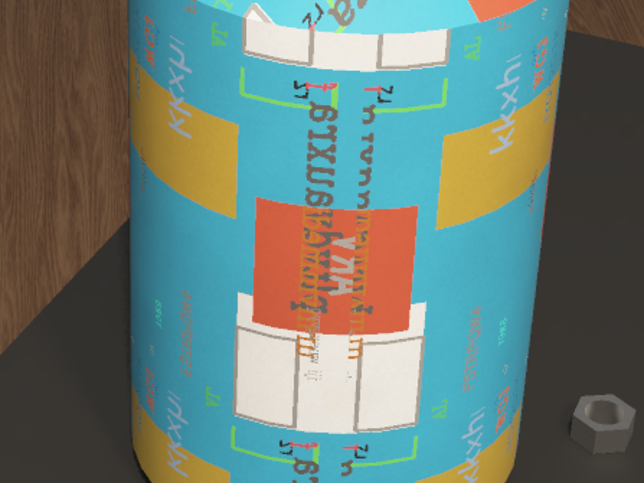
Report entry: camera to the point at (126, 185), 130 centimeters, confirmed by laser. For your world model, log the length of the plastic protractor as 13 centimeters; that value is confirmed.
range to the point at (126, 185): 130 centimeters
